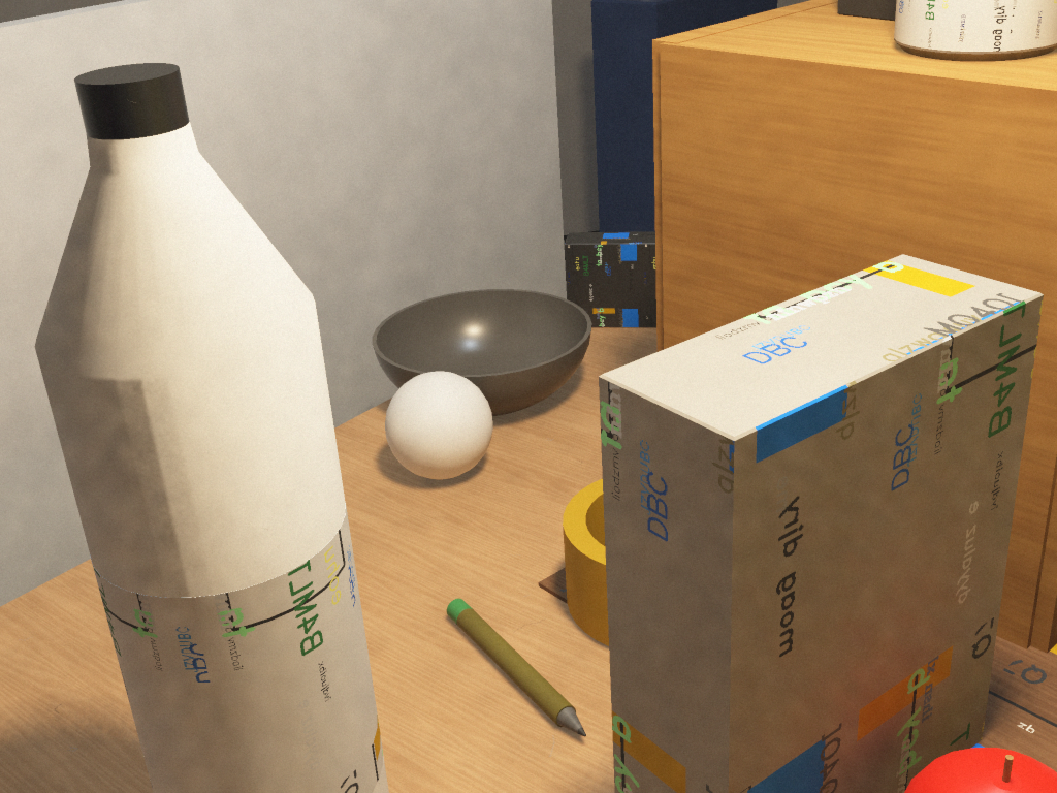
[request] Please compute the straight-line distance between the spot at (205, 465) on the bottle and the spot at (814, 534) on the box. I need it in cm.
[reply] 19.2
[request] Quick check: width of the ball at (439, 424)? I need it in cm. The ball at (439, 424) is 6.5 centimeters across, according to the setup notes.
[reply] 6.5
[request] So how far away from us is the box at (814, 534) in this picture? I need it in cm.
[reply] 38.6
